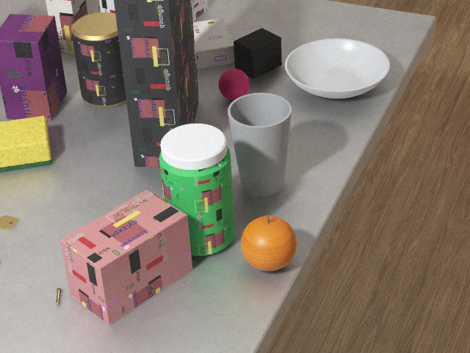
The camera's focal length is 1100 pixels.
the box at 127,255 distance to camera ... 1129 mm
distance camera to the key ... 1295 mm
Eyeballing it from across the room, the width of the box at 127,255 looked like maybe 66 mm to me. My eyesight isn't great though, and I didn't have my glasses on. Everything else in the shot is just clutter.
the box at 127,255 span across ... 101 mm
